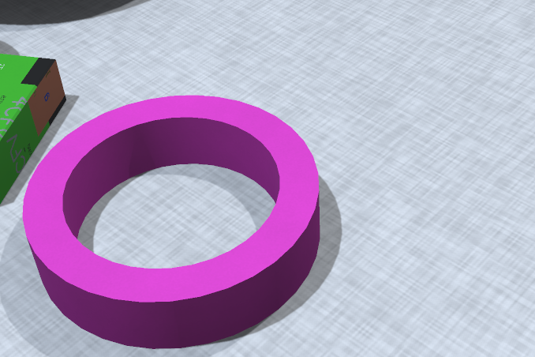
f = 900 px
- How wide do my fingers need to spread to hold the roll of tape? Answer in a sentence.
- In reality, the roll of tape is 9.8 cm wide.
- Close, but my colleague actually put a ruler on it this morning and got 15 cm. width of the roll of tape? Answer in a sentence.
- Measured across, the roll of tape comes to 15 cm.
